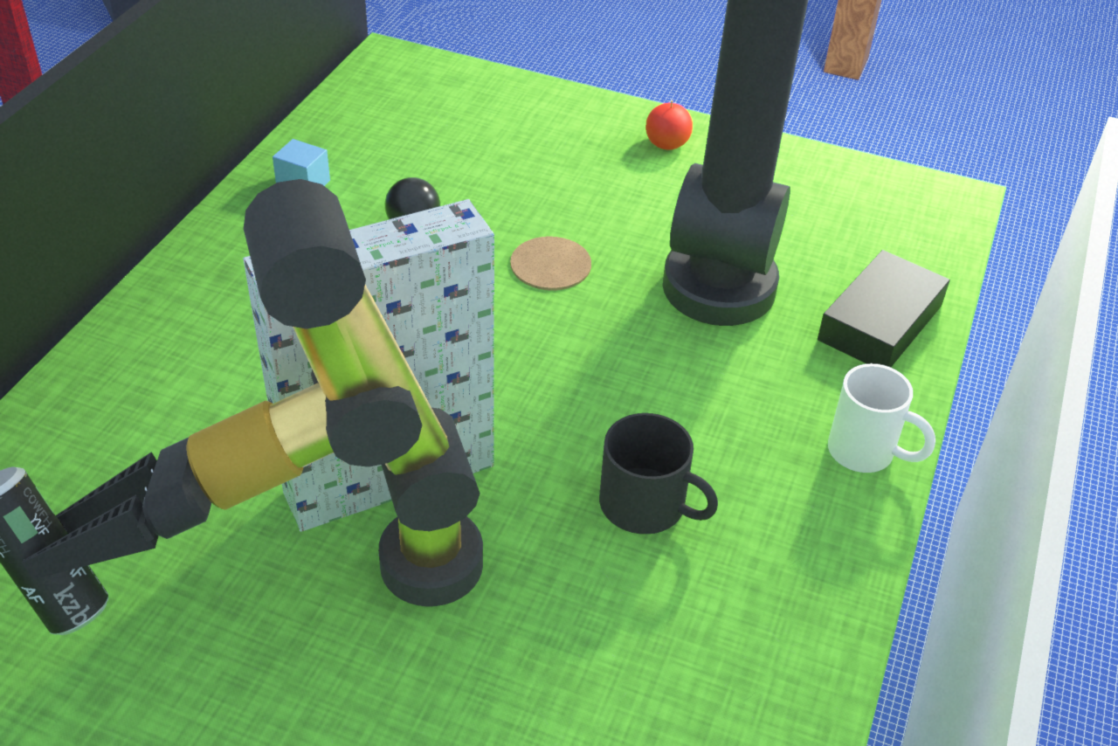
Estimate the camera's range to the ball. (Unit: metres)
1.5 metres.
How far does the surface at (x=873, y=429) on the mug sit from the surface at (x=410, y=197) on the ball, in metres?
0.6 metres.
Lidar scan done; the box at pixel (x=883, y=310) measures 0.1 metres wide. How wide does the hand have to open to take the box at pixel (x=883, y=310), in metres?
0.1 metres.
